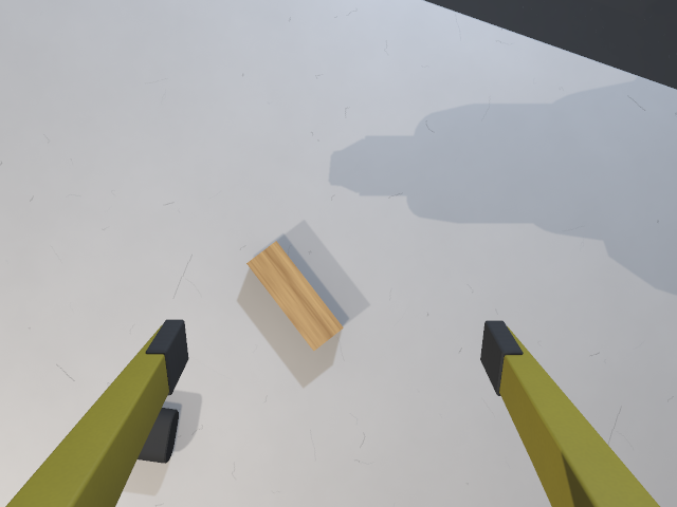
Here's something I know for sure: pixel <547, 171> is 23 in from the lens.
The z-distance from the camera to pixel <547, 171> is 23 in.
